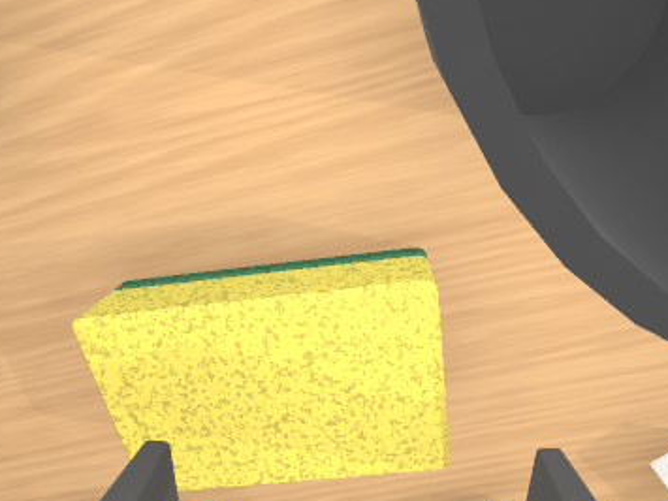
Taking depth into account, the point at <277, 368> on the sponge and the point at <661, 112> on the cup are 10.4 cm apart.
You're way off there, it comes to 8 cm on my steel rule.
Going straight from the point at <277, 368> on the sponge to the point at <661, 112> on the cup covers 8 cm.
